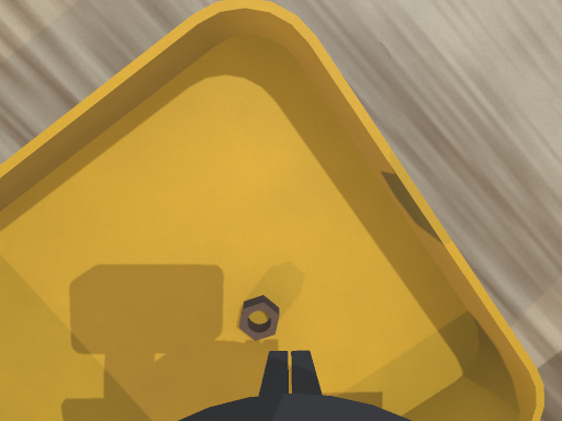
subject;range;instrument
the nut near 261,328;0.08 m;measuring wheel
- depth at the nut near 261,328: 0.08 m
